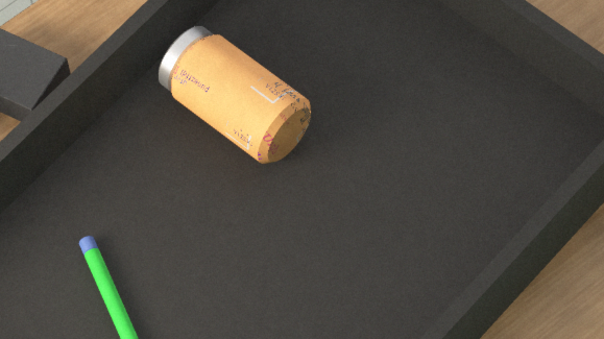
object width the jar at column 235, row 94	0.07 m
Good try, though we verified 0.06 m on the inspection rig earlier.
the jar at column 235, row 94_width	0.06 m
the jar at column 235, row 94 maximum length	0.12 m
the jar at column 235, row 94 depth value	2.3 m
